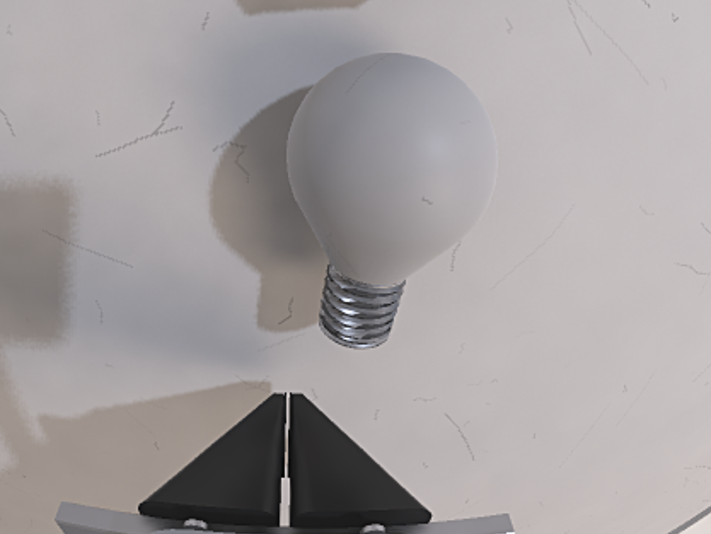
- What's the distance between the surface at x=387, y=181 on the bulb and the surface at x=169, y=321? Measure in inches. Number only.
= 3.3
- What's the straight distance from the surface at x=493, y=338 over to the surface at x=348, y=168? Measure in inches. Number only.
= 3.5
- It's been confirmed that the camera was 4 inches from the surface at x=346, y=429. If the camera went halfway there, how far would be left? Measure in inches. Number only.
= 2
